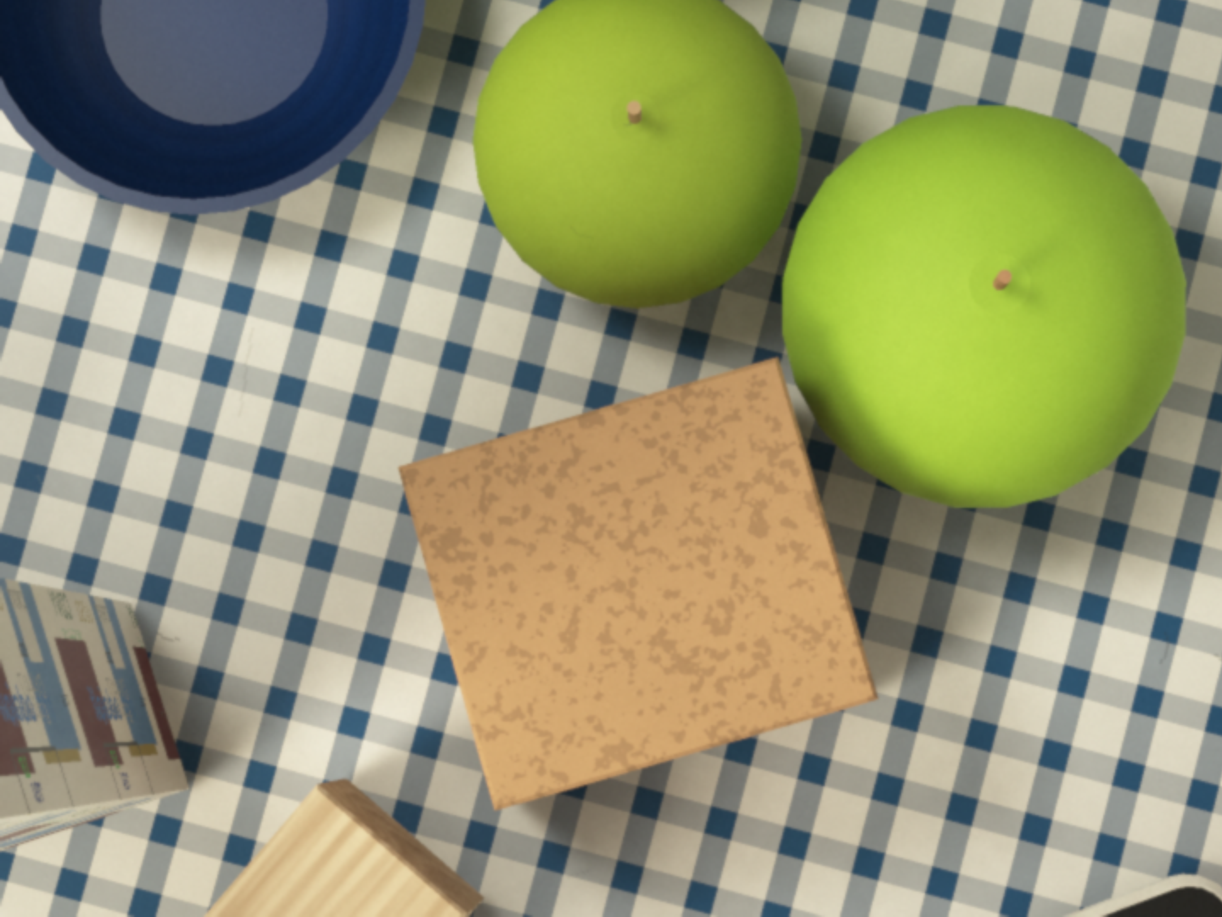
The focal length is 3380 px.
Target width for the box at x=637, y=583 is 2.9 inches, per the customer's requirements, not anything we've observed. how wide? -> It measures about 2.8 inches.
